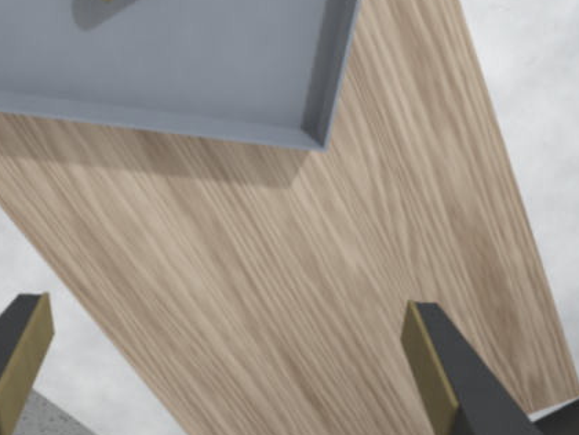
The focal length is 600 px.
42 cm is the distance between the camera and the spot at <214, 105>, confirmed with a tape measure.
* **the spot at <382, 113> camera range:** 43.9 cm
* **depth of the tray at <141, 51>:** 39.7 cm
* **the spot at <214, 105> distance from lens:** 42 cm
